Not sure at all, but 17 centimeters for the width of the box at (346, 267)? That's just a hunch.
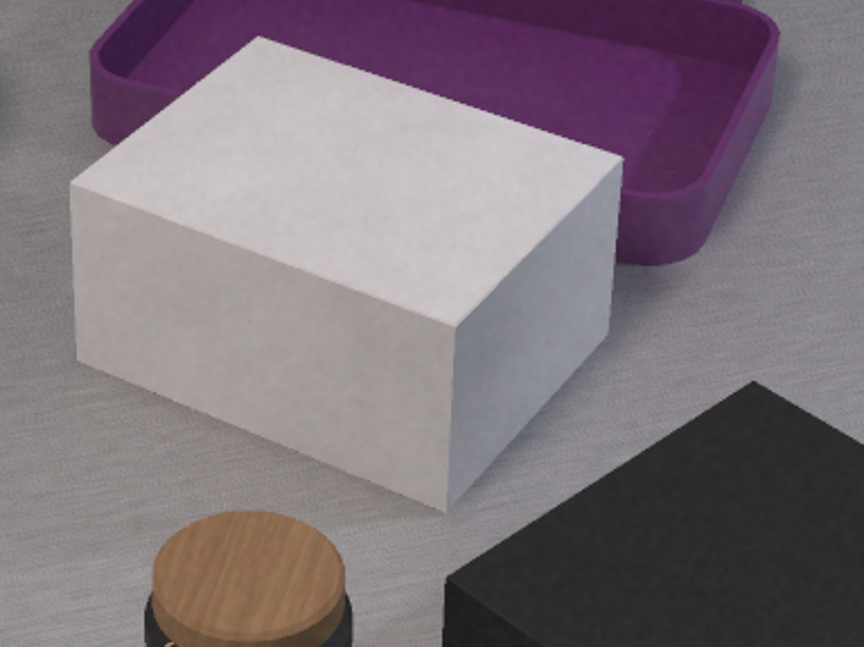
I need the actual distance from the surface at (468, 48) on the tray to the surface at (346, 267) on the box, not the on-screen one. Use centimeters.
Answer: around 33.2 centimeters
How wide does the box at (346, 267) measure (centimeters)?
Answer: around 16.3 centimeters
